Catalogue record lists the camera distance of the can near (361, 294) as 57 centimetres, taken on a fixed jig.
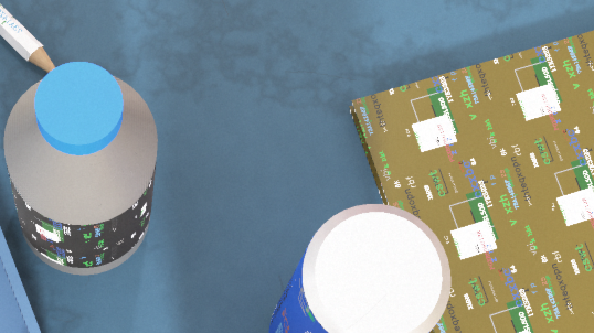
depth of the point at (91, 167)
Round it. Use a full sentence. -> The point at (91, 167) has a depth from the camera of 58 centimetres.
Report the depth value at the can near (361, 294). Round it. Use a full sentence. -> Relative to the camera, the can near (361, 294) sits at a depth of 57 centimetres.
